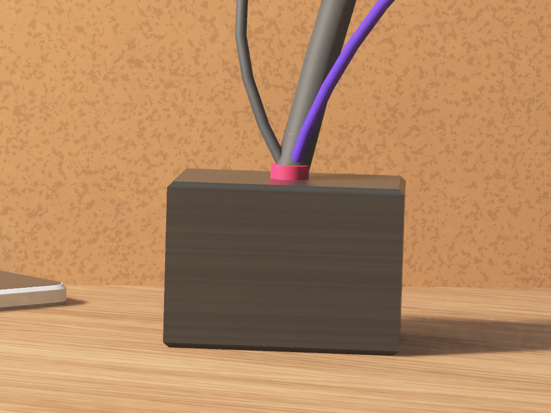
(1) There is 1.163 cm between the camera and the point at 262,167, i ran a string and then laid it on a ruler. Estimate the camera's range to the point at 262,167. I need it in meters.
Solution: It looks closer to 1.163 metres, so I'd double-check that 1.163 cm.
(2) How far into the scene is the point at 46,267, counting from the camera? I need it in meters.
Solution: I'd estimate 1.151 metres.
